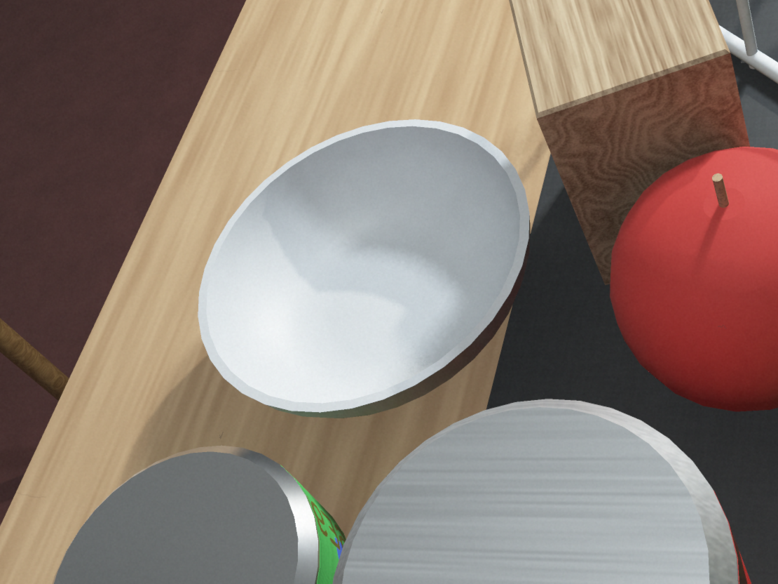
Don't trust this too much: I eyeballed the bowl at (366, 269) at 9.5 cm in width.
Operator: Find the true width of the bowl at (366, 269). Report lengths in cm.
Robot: 11.1
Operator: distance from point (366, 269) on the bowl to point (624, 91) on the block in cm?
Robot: 13
